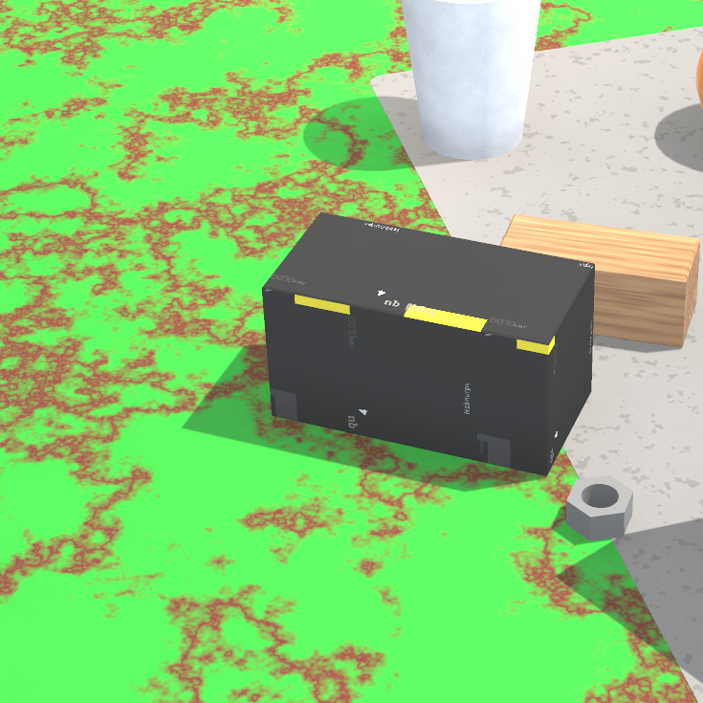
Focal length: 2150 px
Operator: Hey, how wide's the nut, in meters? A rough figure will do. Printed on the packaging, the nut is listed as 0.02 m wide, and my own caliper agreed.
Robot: 0.02 m
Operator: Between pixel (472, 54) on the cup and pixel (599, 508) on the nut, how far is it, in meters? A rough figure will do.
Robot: 0.23 m
